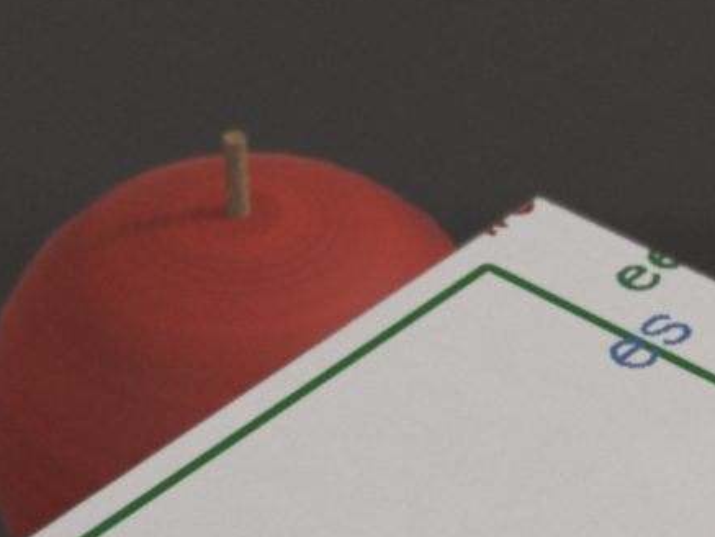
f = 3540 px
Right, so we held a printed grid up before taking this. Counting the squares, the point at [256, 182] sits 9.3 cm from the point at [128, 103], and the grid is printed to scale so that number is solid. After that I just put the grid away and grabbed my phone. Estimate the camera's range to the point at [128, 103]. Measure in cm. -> The depth is 39.7 centimeters.
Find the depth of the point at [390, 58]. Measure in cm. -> Depth: 40.4 centimeters.
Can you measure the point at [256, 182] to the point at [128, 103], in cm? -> I get 9.3 centimeters.
